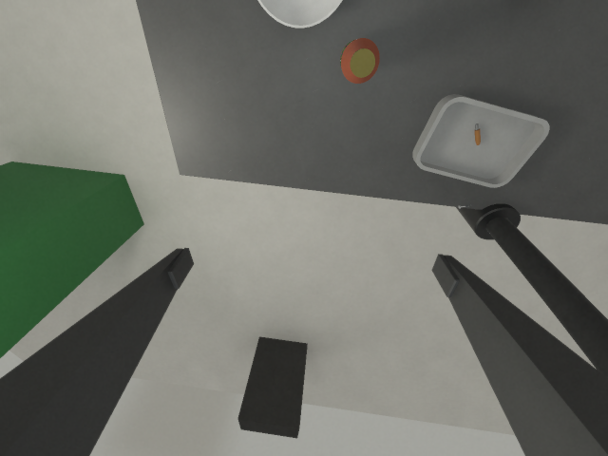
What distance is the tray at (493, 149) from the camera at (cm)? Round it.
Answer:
47
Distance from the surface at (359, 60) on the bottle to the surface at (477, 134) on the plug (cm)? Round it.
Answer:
29
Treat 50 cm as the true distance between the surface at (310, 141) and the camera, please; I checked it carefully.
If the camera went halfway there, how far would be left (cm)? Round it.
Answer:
25
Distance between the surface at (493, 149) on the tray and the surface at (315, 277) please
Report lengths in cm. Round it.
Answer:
173
